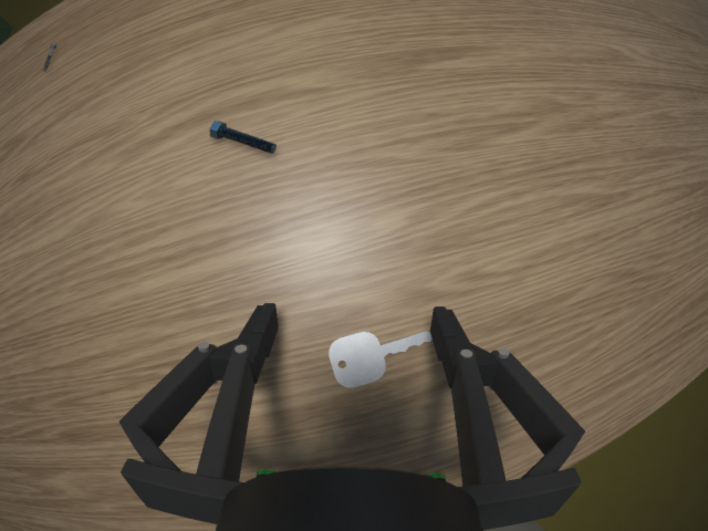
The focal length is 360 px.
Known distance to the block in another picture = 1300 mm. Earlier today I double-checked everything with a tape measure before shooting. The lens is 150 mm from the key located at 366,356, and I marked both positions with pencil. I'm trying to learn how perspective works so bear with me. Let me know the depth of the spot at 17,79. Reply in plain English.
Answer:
The camera is 170 mm from the spot at 17,79.
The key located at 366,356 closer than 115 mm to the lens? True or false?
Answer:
False
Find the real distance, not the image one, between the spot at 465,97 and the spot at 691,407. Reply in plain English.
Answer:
I get 1657 mm.
